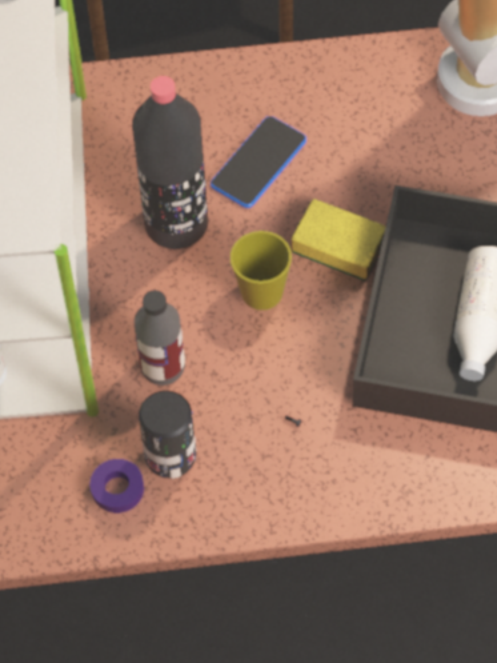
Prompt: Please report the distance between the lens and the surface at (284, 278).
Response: 2.54 m

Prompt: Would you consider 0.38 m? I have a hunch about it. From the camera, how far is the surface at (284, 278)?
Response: 2.54 m

